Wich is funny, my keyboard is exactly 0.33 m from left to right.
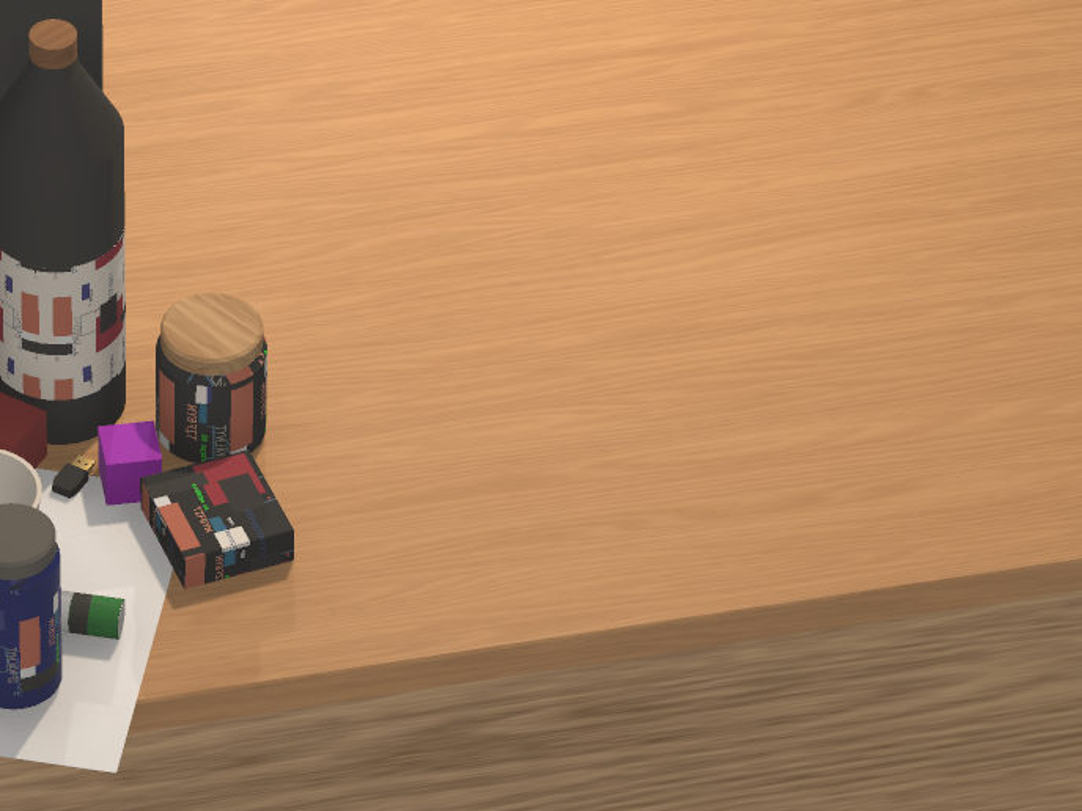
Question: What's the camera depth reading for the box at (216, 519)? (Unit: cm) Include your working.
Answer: Real size: about 8.2 cm
Edge pixels: (156, 535), (278, 502)
Apparent size = sqrt((278 - 156)^2 + (535 - 502)^2) = 126 px
Focal length: about 5850 px
Distance = focal length * real size / apparent size = 5850 * 8.2 / 126 = 380.7 cm
